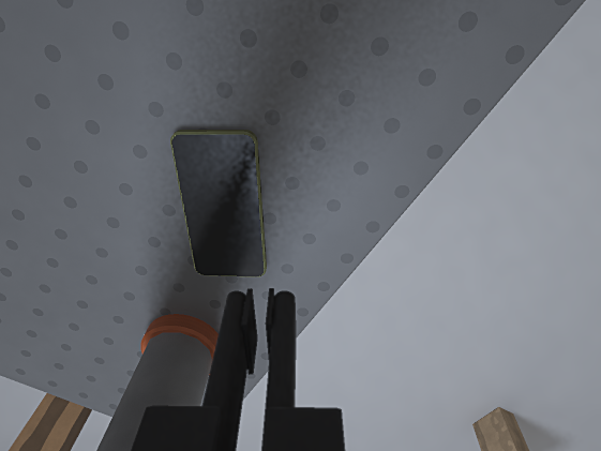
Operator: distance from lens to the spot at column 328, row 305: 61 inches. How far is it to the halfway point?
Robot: 30.5 inches
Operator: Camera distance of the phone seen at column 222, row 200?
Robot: 13.7 inches
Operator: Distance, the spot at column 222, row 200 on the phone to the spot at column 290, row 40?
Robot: 5.6 inches
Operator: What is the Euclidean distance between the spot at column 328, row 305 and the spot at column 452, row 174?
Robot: 26.5 inches
